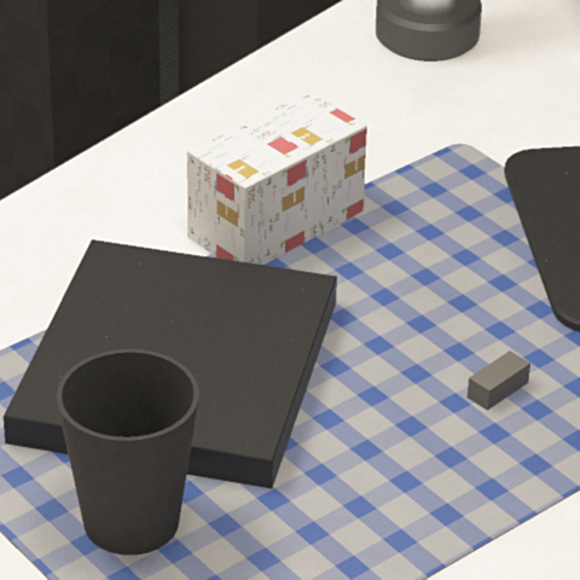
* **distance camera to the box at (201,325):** 1.57 m
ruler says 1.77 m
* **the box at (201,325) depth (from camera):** 1.77 m
